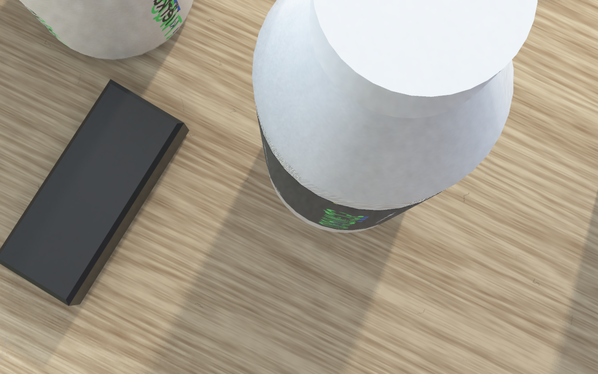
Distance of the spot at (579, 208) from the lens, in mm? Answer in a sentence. The z-distance from the camera to the spot at (579, 208) is 228 mm.
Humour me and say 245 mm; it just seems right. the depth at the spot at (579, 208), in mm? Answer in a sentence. Seen from the camera, the spot at (579, 208) lies at a depth of 228 mm.
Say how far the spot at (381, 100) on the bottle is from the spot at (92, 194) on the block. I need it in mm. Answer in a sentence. The segment joining the spot at (381, 100) on the bottle and the spot at (92, 194) on the block has a length of 135 mm.
